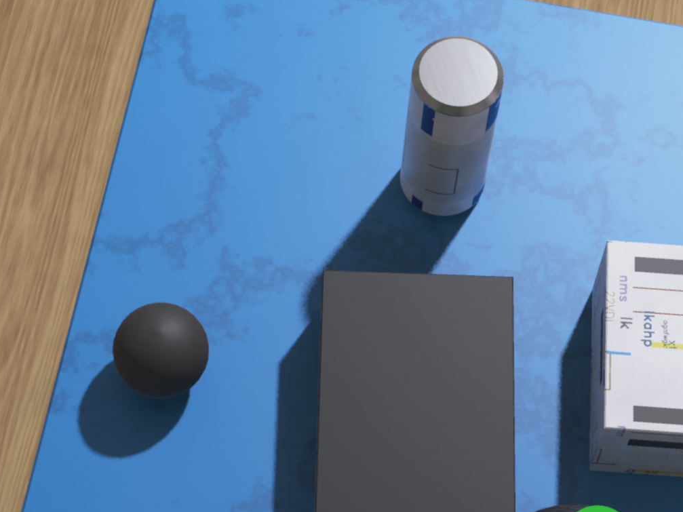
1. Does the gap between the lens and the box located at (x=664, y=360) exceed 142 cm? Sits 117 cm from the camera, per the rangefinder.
no
